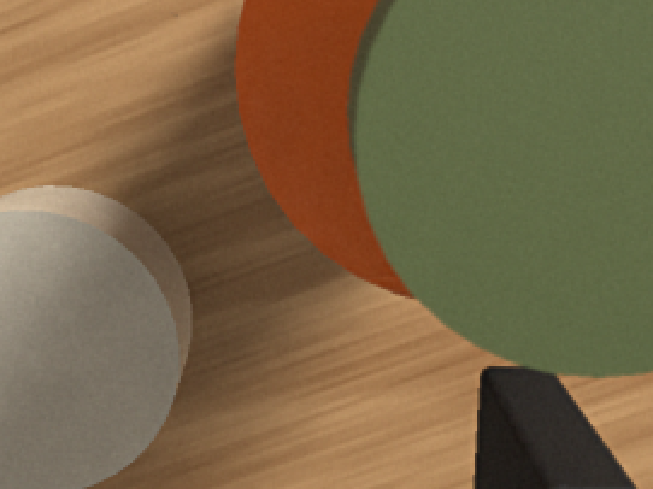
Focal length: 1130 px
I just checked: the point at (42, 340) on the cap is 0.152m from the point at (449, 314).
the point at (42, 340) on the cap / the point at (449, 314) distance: 0.152m.
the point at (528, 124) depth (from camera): 0.067m.
